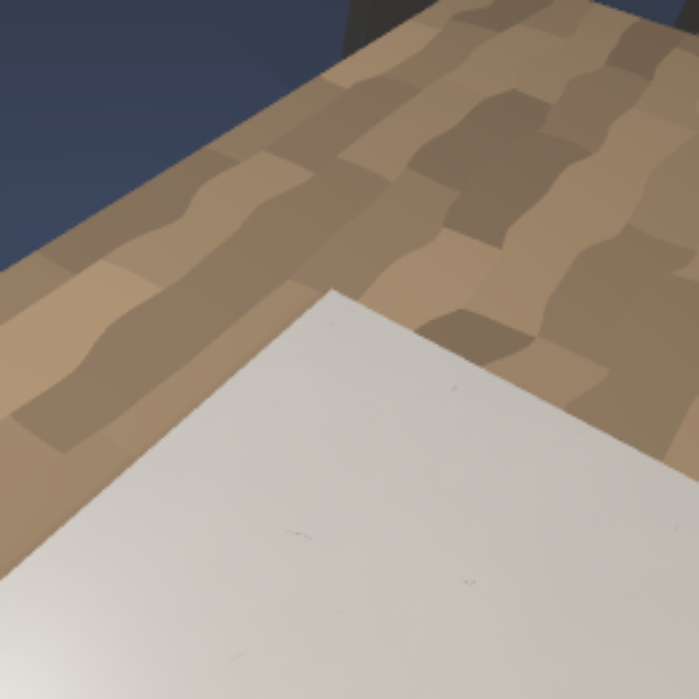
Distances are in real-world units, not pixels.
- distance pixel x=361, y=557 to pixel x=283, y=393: 0.09m
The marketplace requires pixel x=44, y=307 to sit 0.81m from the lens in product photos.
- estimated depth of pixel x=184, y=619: 0.23m
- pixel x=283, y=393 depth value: 0.32m
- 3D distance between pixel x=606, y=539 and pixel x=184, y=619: 0.18m
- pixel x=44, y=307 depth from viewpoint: 0.34m
